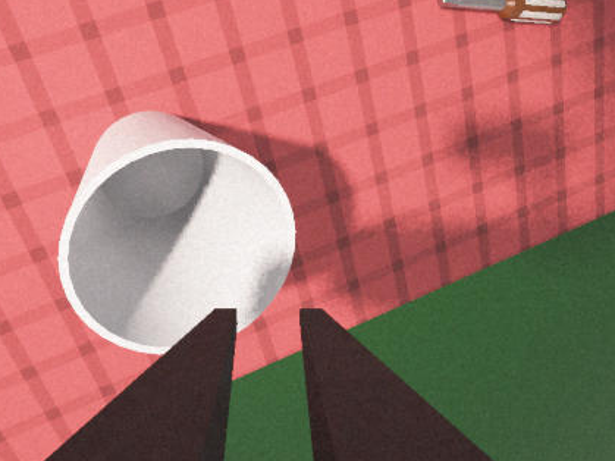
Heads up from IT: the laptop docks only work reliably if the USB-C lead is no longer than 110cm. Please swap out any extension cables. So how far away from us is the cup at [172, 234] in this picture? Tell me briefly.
That's 28.1cm.

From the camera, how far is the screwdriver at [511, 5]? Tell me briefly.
The depth is 31cm.

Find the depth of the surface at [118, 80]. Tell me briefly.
26.2cm or so.

